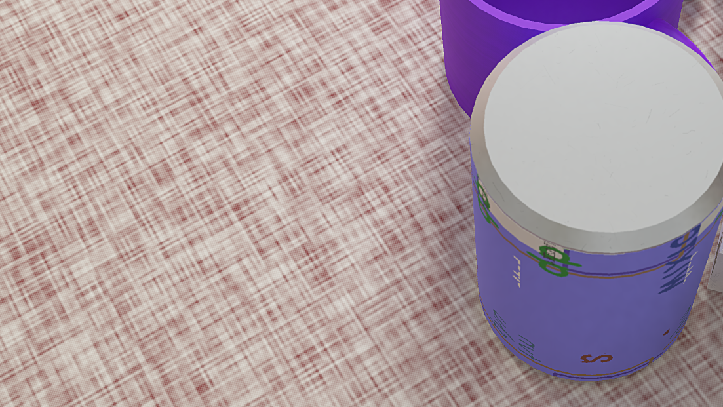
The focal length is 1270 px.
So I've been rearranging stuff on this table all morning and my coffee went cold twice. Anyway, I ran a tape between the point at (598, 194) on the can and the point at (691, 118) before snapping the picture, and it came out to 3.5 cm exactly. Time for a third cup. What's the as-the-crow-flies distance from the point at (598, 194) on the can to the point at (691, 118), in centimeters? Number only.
3.5
